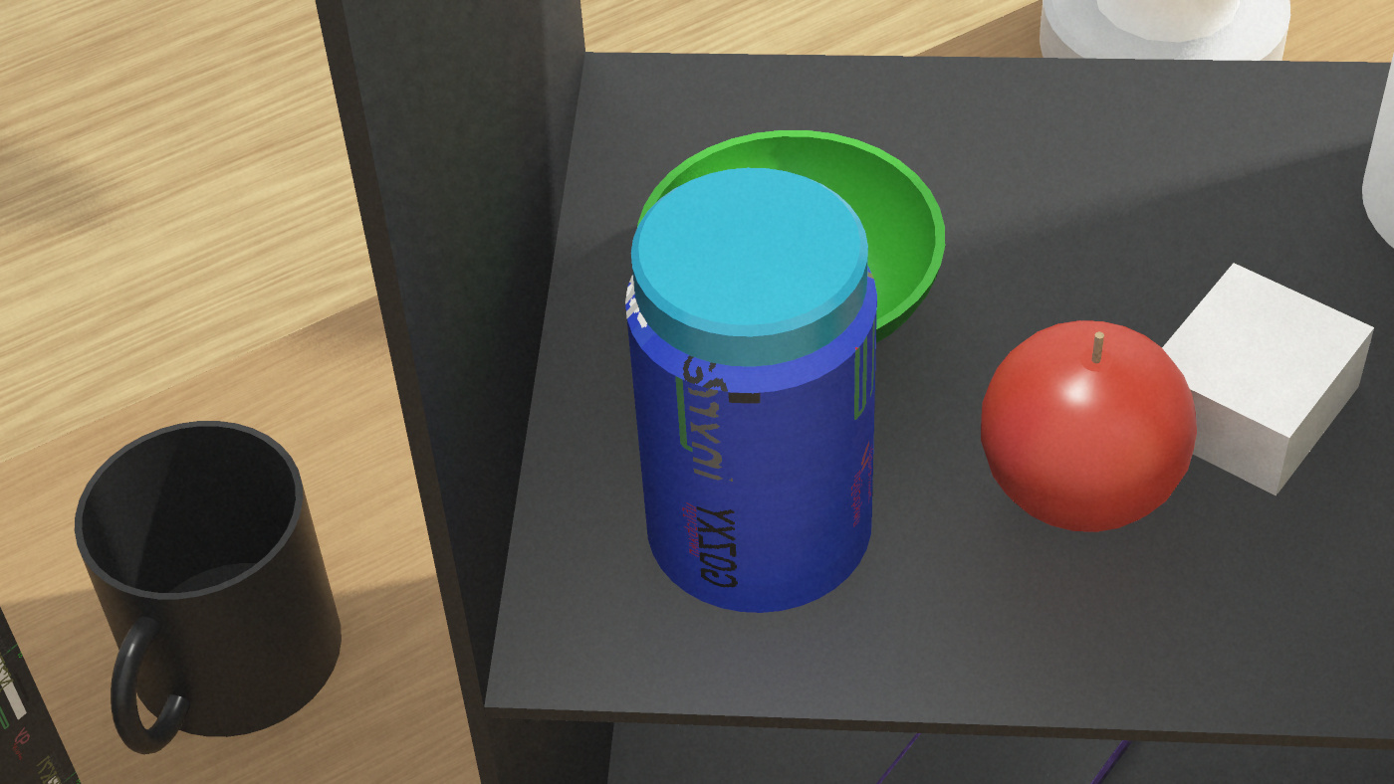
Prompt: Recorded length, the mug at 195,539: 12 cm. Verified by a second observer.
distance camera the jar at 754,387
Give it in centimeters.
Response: Approx. 51.9 cm

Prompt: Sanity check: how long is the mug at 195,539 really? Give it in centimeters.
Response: 12 cm

